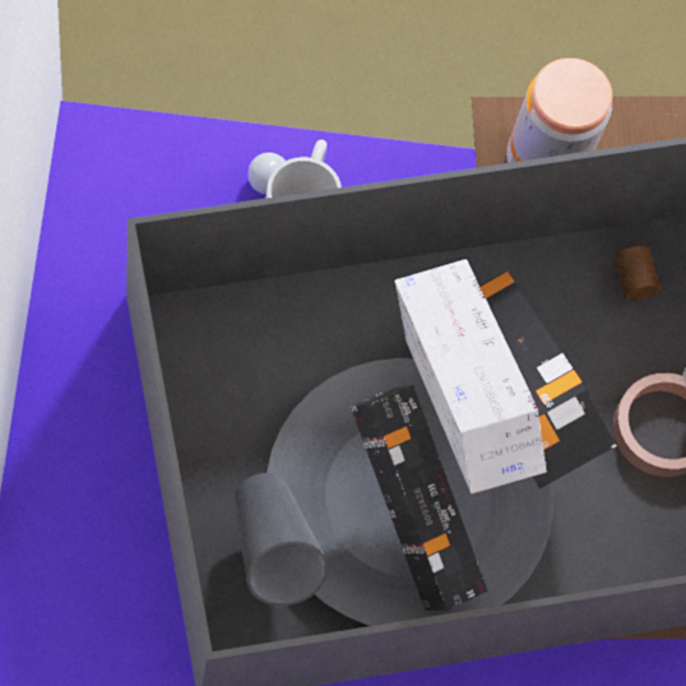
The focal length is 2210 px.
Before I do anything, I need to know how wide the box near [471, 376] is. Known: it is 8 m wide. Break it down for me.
8 m can't be right, so I'll go by the picture.
Distance from the camera ≈ 182.4 cm
Opposite edges: (430, 393), (512, 358)
Span in the image = √((512 - 430)² + (393 - 358)²) = 89 px
Physical span = distance from the camera × span in the image / focal length = 182.4 × 89 / 2210 = 7.3 cm
